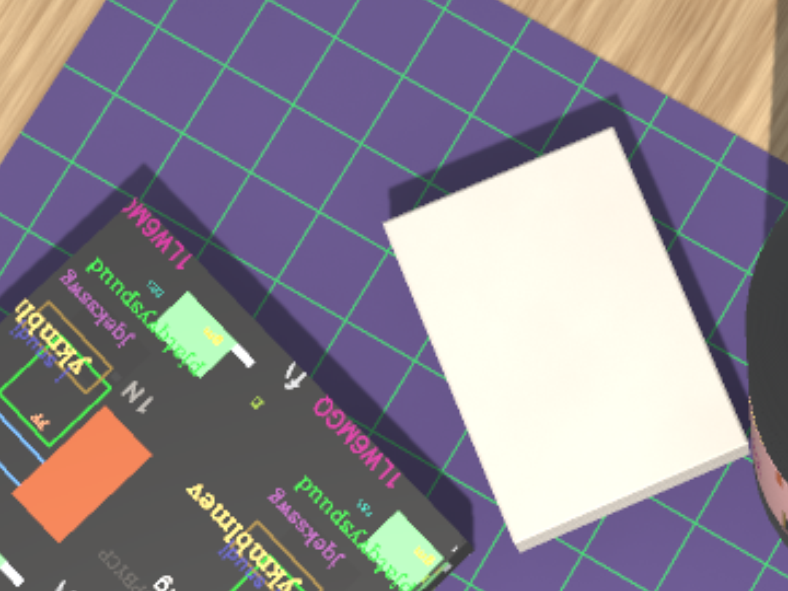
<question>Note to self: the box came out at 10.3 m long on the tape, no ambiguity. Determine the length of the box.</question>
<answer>It looks closer to 10.3 cm, so I'd double-check that 10.3 m.</answer>
